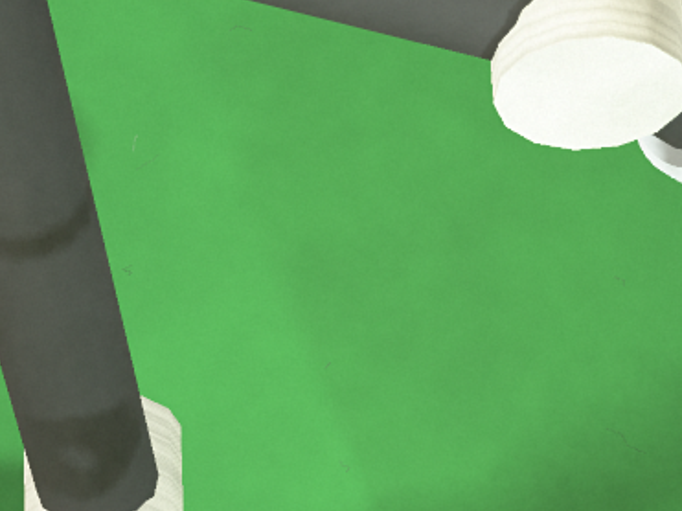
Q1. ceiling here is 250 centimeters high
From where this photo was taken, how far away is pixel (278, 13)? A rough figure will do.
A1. The camera sees pixel (278, 13) at a depth of 209 centimeters.

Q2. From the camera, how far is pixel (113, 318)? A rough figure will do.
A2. The camera is separated from pixel (113, 318) by 160 centimeters.

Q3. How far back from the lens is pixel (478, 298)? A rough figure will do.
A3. The depth of pixel (478, 298) is 200 centimeters.

